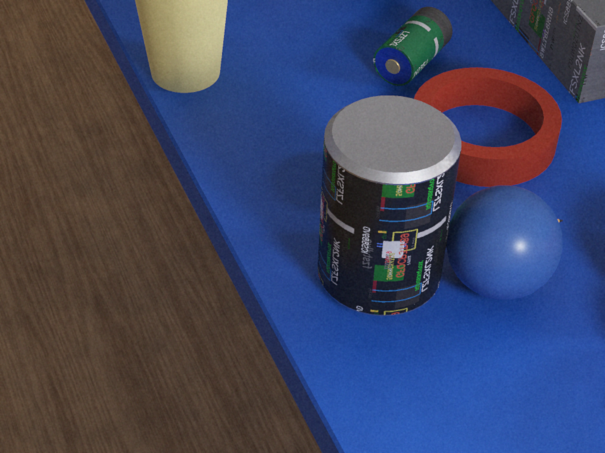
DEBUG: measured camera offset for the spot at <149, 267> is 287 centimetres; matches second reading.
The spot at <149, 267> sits 287 centimetres from the camera.
